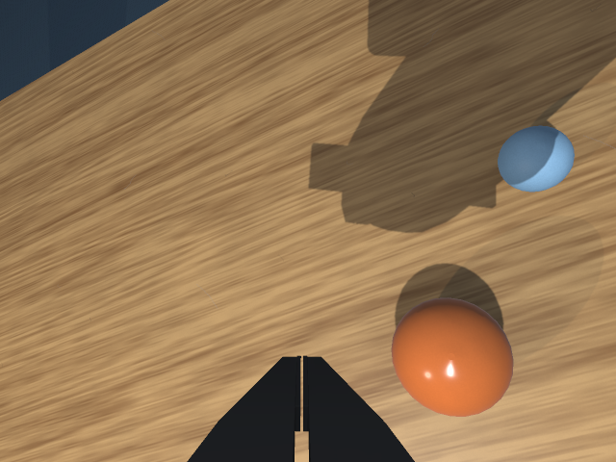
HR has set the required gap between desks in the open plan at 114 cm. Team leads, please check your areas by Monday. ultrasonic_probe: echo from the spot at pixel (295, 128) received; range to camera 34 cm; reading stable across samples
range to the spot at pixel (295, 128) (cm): 34
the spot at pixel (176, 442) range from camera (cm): 30
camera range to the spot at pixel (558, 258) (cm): 25
